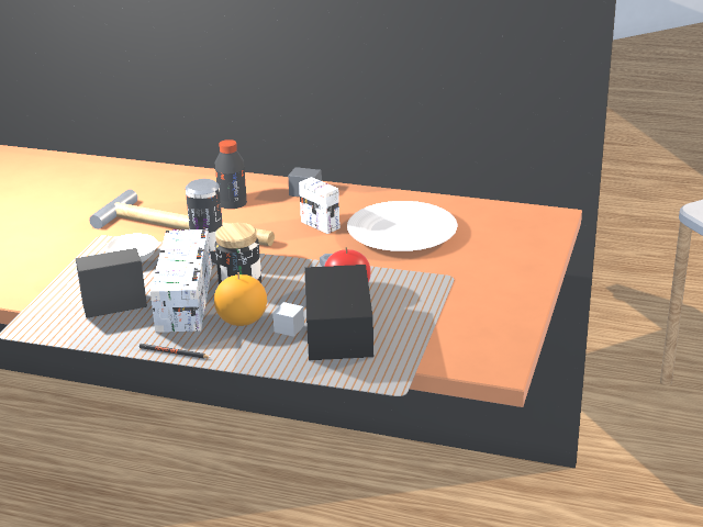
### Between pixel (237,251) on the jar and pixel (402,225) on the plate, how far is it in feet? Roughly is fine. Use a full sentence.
The straight-line distance between pixel (402,225) on the plate and pixel (237,251) on the jar is 1 foot.

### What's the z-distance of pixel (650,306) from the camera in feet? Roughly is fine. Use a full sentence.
Measured from the camera, pixel (650,306) is 10 feet away.

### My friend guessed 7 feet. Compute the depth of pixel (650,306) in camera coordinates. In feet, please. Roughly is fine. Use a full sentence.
The camera is separated from pixel (650,306) by 10 feet.

